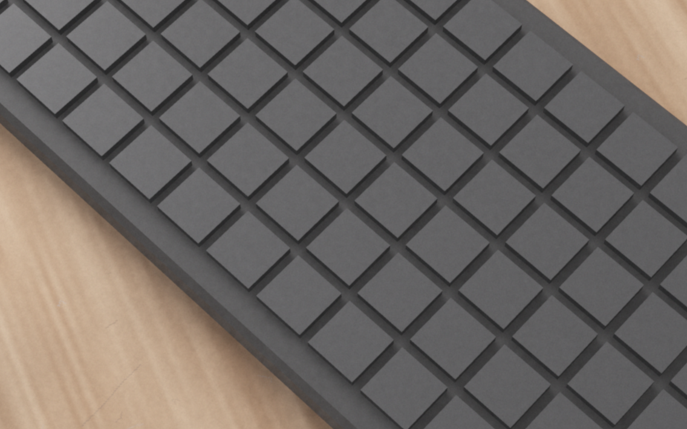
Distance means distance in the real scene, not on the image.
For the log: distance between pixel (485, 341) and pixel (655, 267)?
5.1 cm.
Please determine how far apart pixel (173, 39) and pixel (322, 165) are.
5.8 cm.
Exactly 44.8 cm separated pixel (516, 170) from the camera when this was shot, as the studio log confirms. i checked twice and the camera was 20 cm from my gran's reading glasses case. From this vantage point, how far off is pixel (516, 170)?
44.8 cm.
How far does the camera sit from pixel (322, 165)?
44.7 cm.
